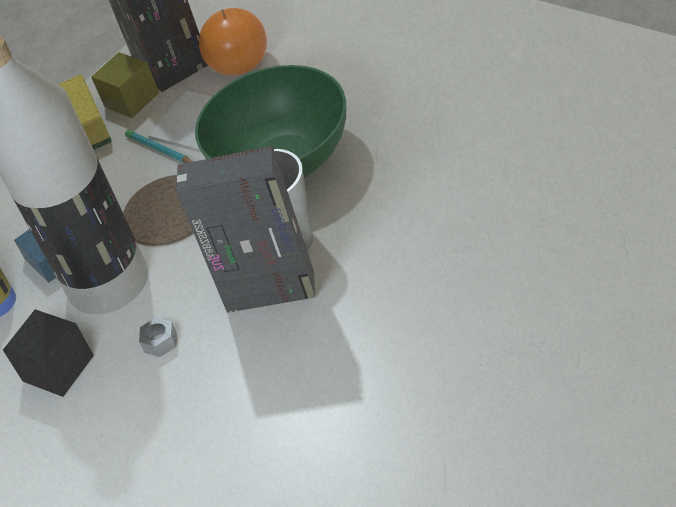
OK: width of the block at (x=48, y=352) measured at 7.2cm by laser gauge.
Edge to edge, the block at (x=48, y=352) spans 7.2cm.
